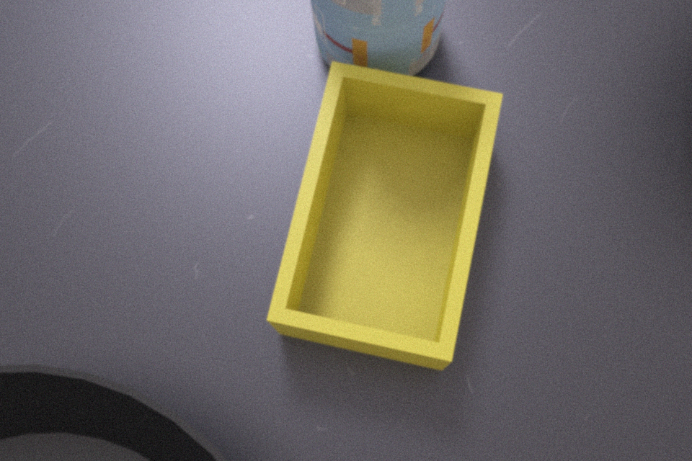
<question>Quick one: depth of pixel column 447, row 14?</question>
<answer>Depth: 39.9 centimetres.</answer>
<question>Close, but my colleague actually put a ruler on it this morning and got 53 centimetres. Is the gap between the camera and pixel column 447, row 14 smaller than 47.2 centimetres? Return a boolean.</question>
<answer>False</answer>
